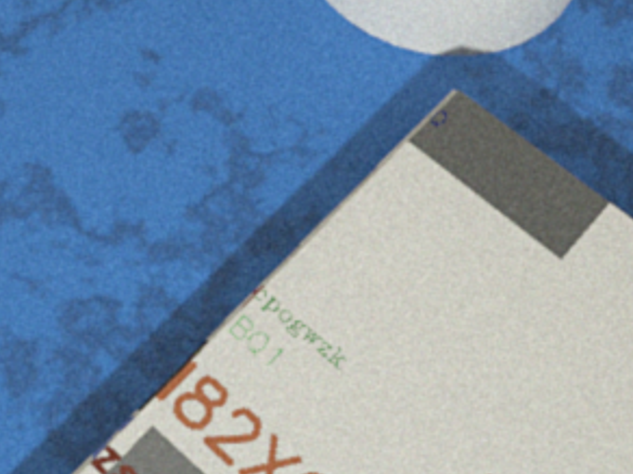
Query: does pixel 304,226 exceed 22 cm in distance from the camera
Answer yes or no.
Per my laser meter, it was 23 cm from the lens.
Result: Yes.
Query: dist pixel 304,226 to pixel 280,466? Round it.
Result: About 6 cm.
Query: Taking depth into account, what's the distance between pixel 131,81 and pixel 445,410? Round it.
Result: About 11 cm.
